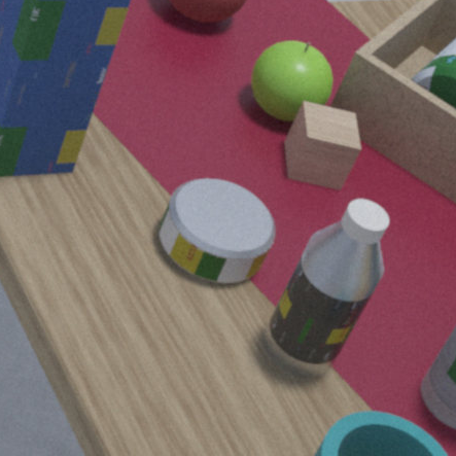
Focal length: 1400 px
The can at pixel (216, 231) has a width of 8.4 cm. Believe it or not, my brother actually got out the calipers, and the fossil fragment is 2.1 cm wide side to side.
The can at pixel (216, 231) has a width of 8.4 cm.
